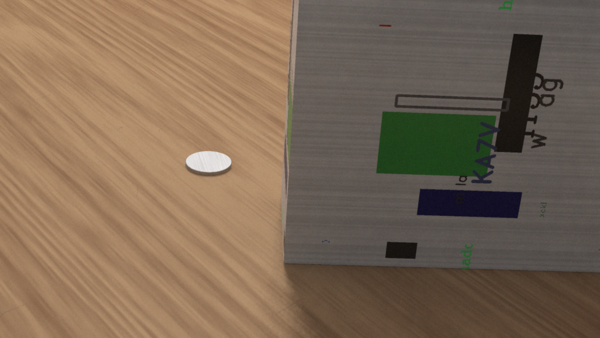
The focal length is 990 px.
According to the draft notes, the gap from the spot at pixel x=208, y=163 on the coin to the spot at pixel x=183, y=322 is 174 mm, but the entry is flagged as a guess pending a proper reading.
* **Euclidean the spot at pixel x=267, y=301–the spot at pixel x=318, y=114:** 80 mm
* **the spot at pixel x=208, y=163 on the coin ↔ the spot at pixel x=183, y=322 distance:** 133 mm
